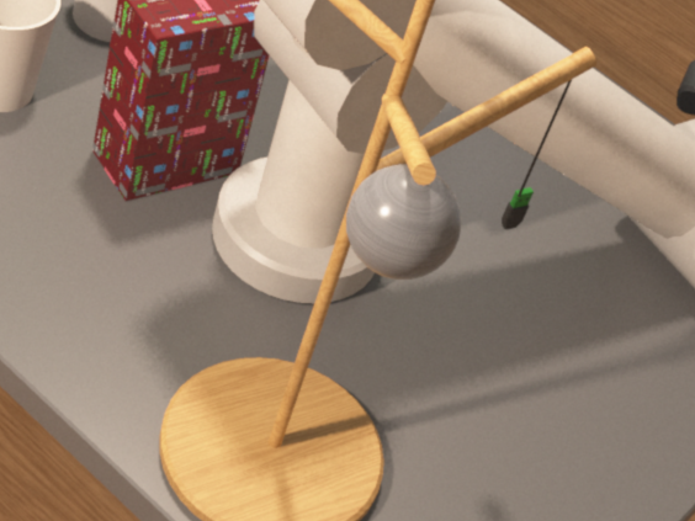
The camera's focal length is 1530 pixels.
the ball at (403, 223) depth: 72.5 cm
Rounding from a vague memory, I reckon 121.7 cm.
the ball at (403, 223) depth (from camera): 72.5 cm
